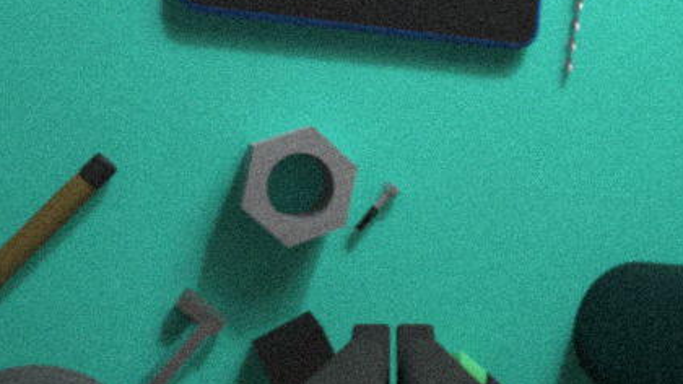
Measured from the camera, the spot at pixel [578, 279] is 33.5 cm away.
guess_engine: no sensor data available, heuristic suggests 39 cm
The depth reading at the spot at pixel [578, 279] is 33.5 cm.
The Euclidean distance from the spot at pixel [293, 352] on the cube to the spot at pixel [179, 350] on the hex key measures 4.2 cm.
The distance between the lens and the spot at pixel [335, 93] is 30.4 cm.
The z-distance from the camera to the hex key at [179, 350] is 29.1 cm.
